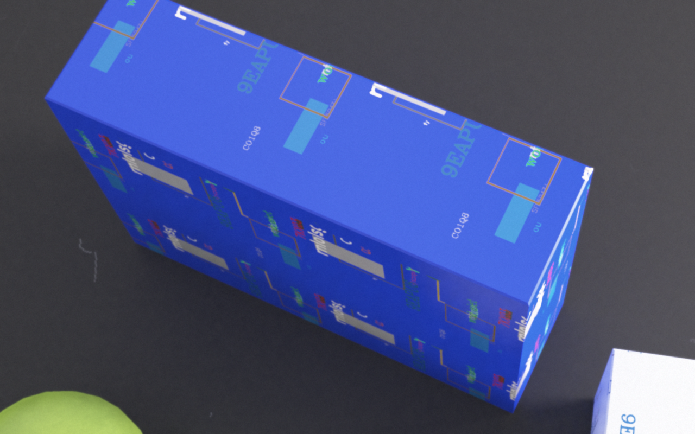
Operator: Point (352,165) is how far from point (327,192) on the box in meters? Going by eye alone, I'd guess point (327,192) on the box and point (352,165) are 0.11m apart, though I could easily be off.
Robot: Somewhere around 0.014m.
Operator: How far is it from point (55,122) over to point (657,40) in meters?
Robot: My estimate is 0.316m.
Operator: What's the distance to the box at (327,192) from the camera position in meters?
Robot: Estimated at 0.469m.
